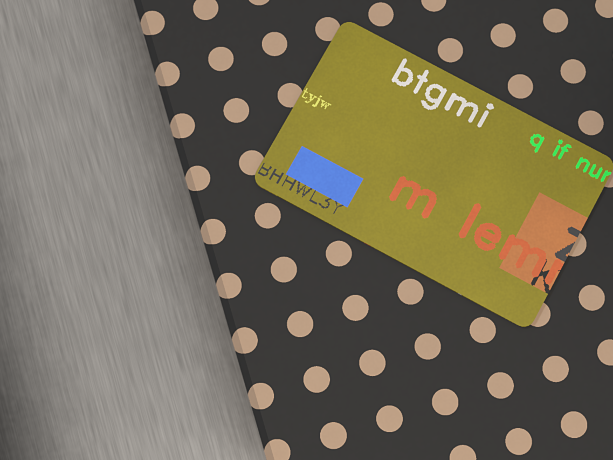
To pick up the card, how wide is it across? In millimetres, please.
About 54 mm
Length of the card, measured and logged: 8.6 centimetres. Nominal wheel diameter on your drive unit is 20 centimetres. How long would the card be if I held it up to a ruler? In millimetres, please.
86 mm
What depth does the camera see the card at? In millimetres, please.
About 433 mm
